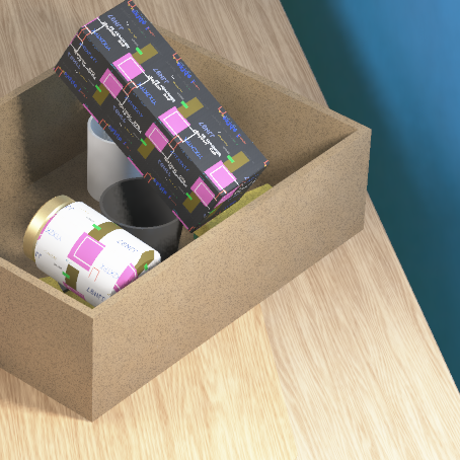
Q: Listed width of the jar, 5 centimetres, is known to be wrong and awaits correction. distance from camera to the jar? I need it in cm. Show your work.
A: Physical size ~ 7.3 cm
Edge pixels: (65, 286), (109, 220)
Size in the image = sqrt((109 - 65)**2 + (286 - 220)**2) = 79 px
Focal length ~ 2800 px
Depth = focal length * physical size / size in the image = 2800 * 7.3 / 79 = 258.7 cm
